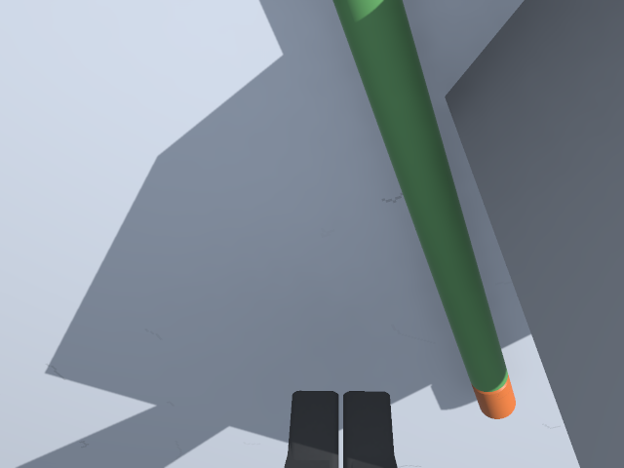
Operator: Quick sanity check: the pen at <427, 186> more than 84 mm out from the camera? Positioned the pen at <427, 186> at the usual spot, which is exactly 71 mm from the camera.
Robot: no
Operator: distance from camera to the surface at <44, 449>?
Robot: 123 mm
